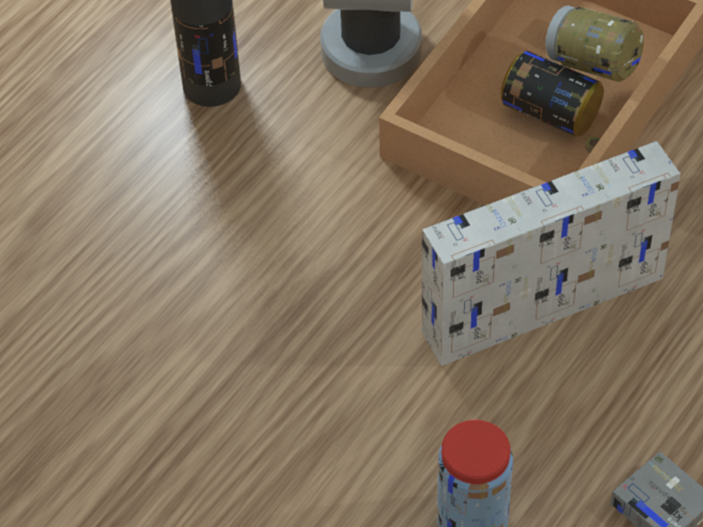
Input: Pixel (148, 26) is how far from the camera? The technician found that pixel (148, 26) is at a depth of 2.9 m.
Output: 2.9 m
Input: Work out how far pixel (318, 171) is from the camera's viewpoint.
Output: approx. 2.73 m
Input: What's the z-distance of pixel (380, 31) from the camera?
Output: approx. 2.77 m
